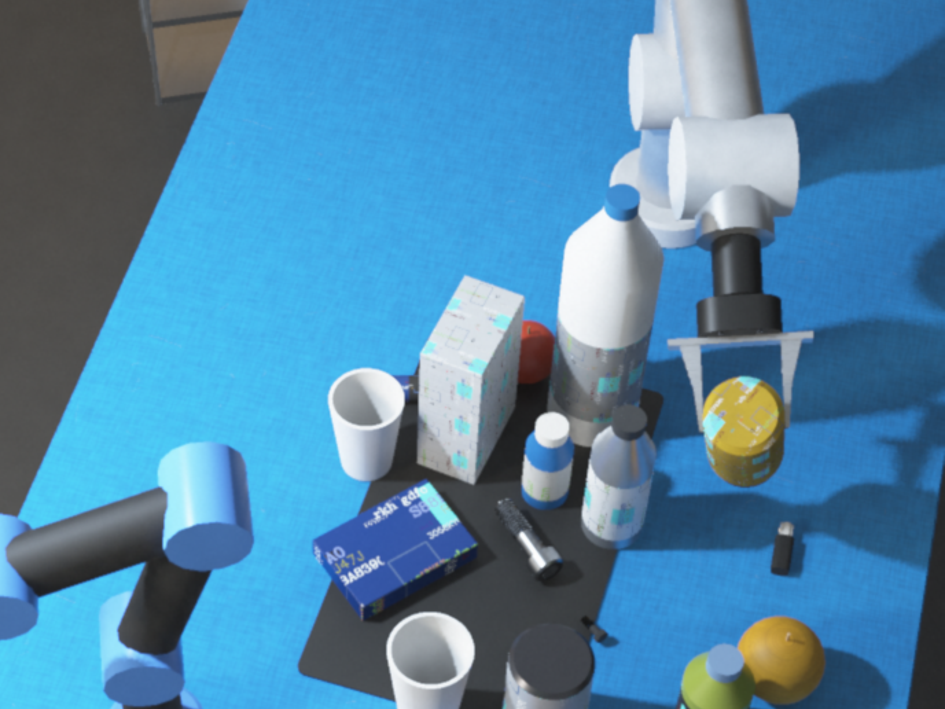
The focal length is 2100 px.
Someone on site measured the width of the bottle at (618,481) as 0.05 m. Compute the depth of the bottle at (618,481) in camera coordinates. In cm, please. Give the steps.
Physical size = 5.0 cm (given)
Opposite edges: (588, 471), (650, 482)
Size in pixels = sqrt((650 - 588)**2 + (482 - 471)**2) = 63 px
Distance = focal length * physical size / size in pixels = 2100 * 5.0 / 63 = 166.7 cm
